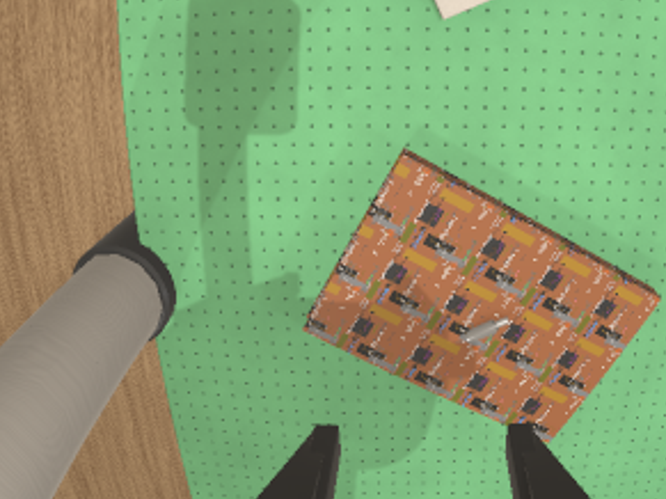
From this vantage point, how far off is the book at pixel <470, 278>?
474 mm
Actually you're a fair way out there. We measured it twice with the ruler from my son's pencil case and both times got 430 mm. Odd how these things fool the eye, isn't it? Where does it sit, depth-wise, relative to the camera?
430 mm
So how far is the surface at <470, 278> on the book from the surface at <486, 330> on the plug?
38 mm
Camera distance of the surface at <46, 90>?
1169 mm
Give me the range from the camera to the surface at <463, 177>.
424 mm
